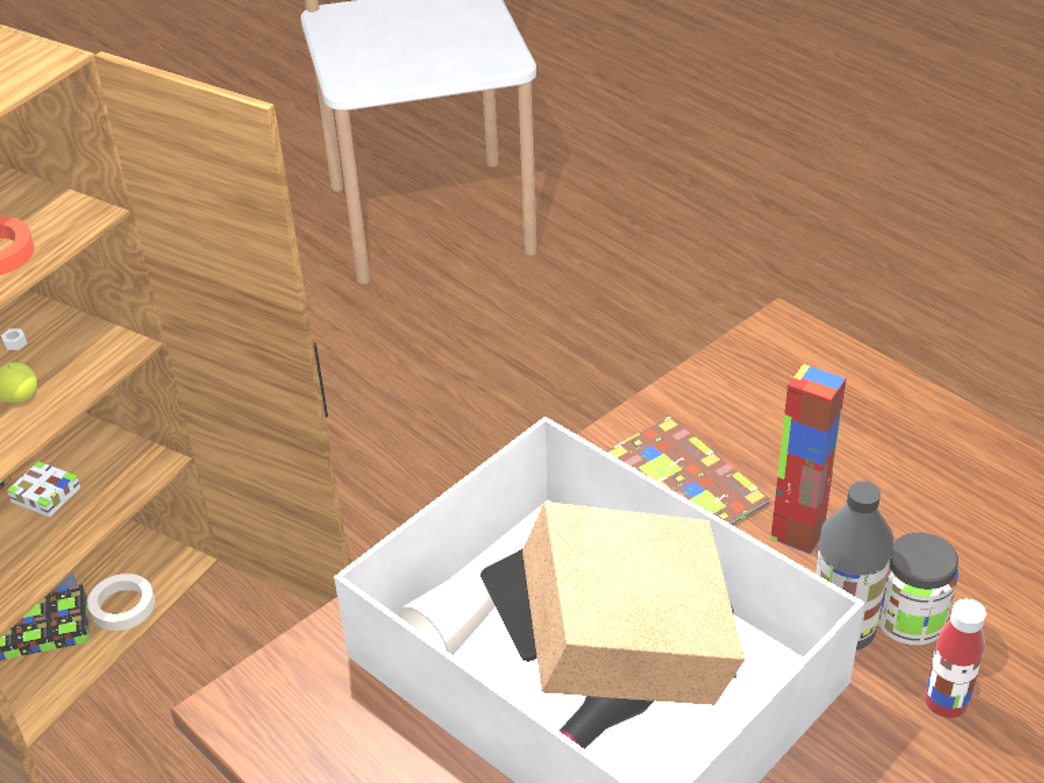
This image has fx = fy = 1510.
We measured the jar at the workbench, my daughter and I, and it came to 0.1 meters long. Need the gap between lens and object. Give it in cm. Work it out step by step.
Actual span = 10.0 cm (your figure)
Edges: (909, 642), (930, 534)
Span in the image = sqrt((930 - 909)^2 + (642 - 534)^2) = 110 px
Distance from the camera = focal length * actual span / span in the image = 1510 * 10.0 / 110 = 137.3 cm
